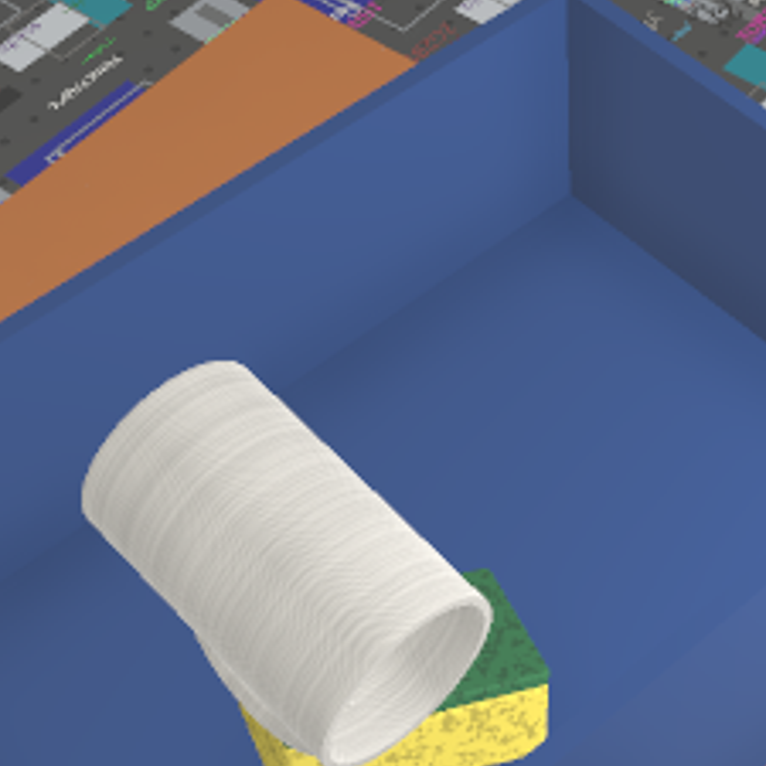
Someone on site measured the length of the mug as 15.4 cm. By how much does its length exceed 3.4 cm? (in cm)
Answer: 12
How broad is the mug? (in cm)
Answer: 7.8
